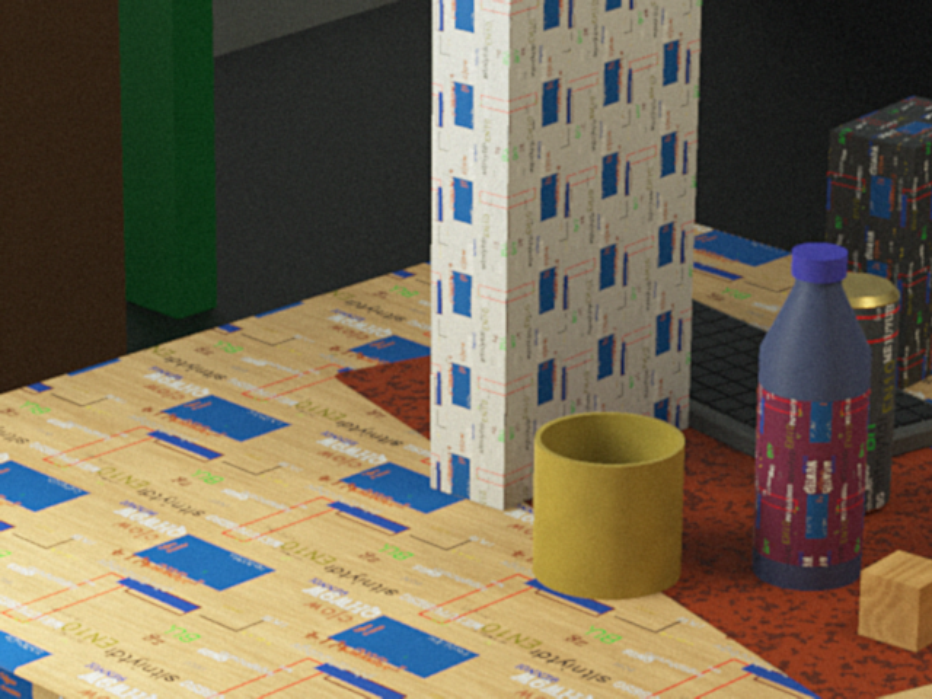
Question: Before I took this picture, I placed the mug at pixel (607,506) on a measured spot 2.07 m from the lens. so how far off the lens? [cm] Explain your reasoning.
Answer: Depth = 207.0 cm (as stated)
There's nothing to calculate: the depth is 207.0 cm.
